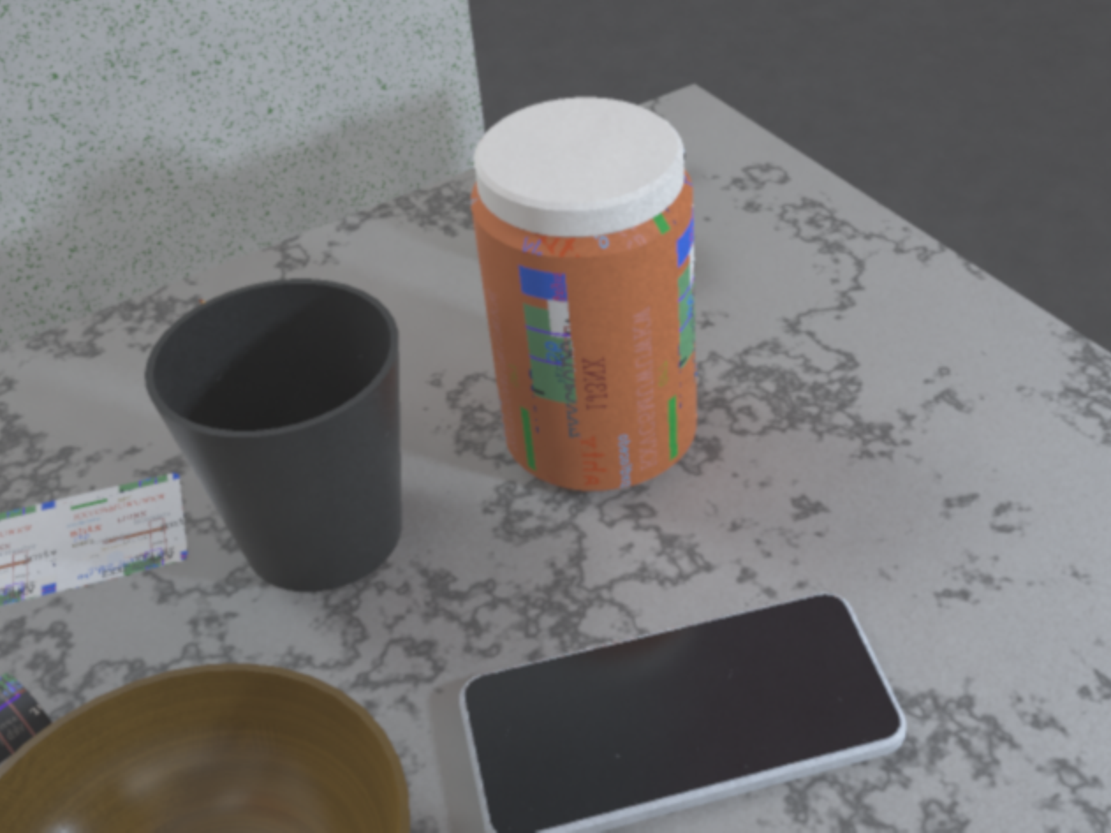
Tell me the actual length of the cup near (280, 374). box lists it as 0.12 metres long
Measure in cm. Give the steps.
Actual size ~ 12.0 cm, as given
Answer: 12.0 cm
